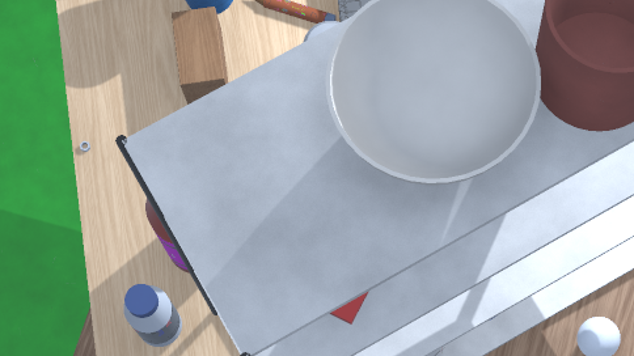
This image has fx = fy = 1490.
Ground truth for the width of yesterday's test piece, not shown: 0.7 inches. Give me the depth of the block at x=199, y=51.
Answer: 59.8 inches
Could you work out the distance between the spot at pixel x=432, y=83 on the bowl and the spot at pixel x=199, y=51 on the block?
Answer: 21.8 inches
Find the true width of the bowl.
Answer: 5.4 inches
